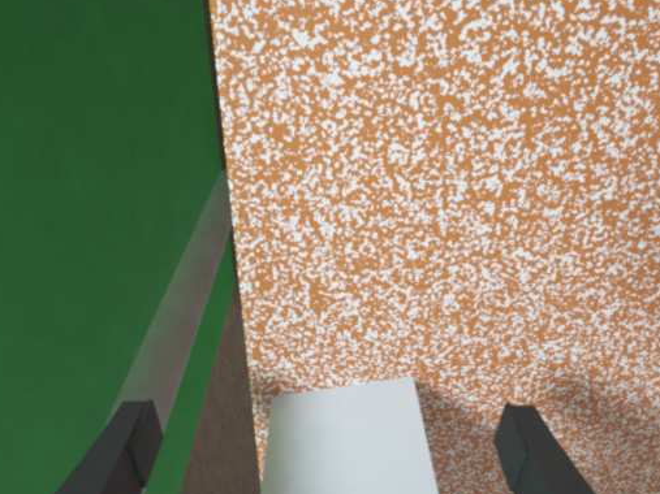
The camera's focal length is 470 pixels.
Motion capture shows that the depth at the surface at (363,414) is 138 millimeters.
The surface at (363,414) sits 138 millimeters from the camera.
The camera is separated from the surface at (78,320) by 384 millimeters.
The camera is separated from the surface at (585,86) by 101 millimeters.
